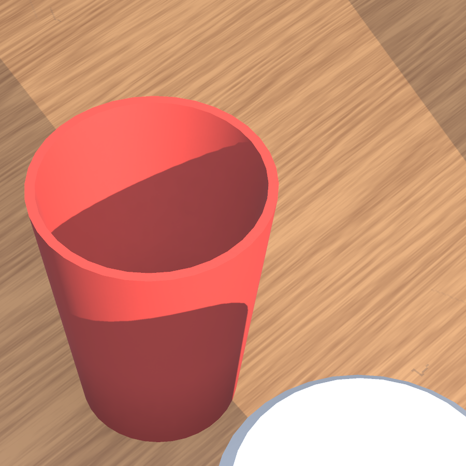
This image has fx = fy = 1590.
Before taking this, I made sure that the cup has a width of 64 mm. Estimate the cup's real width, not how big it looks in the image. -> 64 mm
